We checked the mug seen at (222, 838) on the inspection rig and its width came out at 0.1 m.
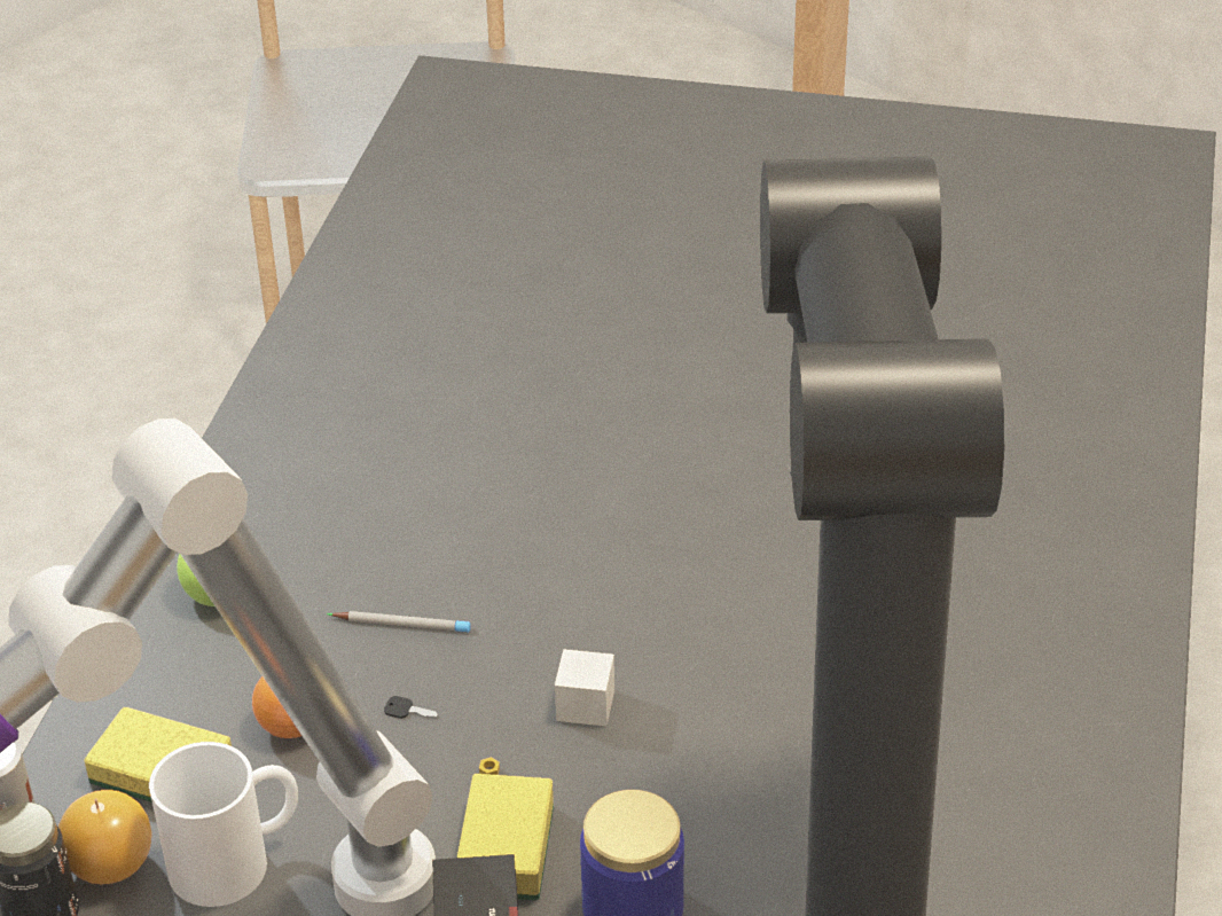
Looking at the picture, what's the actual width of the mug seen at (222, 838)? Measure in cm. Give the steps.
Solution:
Physical size ≈ 10.0 cm, as given
Answer: 10.0 cm
